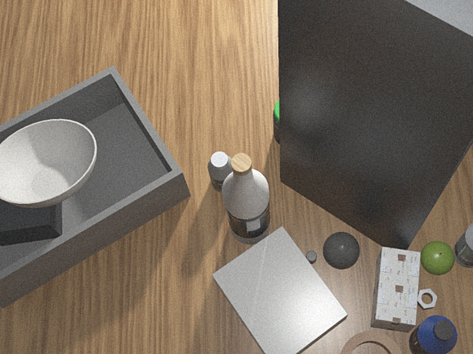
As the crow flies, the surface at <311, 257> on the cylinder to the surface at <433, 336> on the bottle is 0.264 meters.
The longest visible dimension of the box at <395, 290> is 0.136 meters.
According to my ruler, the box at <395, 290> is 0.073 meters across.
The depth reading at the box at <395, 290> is 1.156 meters.
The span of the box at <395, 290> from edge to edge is 0.073 meters.
